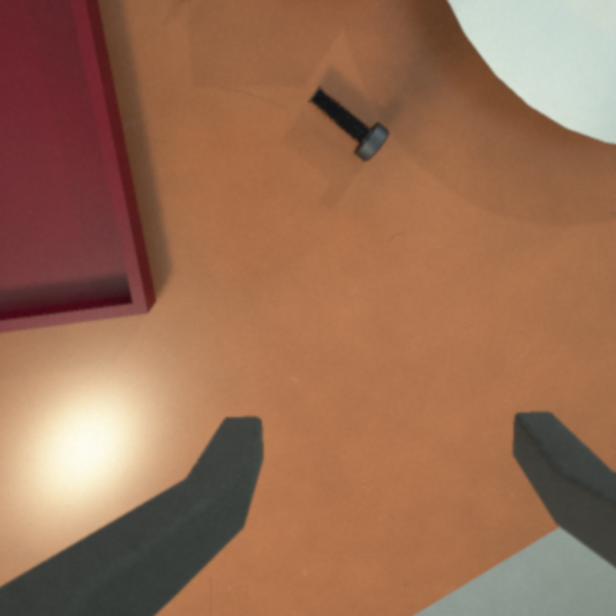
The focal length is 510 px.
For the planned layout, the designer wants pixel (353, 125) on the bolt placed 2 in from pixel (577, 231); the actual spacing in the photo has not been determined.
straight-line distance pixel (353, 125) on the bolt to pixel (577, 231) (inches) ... 4.4
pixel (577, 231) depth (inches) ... 8.5
